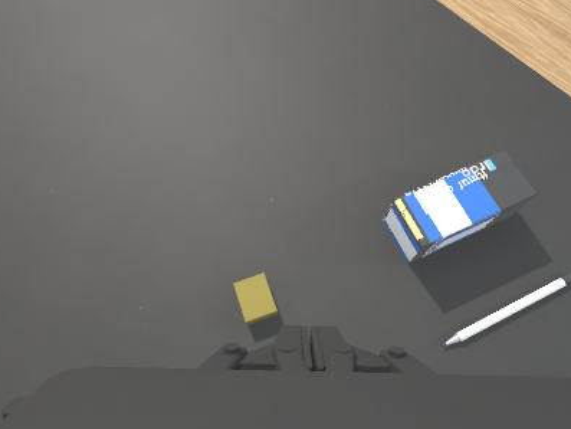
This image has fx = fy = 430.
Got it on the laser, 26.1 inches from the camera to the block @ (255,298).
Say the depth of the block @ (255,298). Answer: 26.1 inches.
